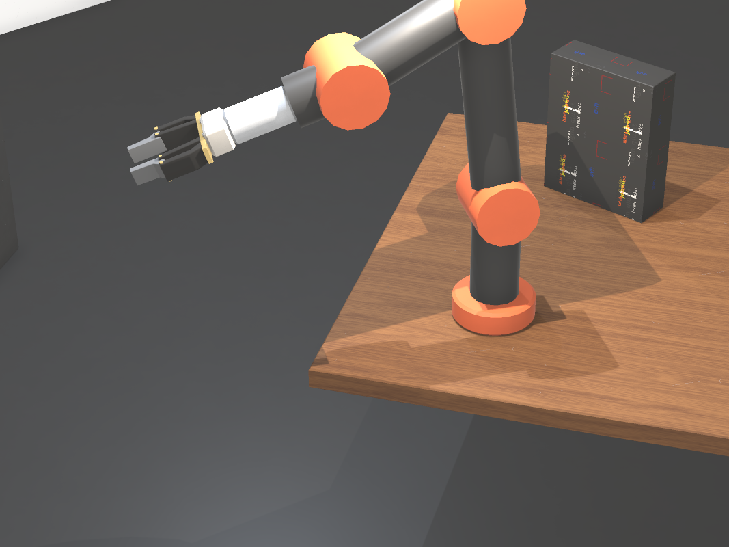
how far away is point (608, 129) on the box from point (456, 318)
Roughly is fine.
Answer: about 0.4 m
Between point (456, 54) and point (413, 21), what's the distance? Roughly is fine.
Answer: about 2.4 m
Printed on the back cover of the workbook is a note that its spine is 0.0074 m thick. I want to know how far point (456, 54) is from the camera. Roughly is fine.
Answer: about 4.5 m
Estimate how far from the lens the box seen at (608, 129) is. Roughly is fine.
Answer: about 2.5 m
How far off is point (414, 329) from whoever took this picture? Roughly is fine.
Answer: about 2.3 m
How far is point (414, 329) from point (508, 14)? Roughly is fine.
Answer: about 0.5 m
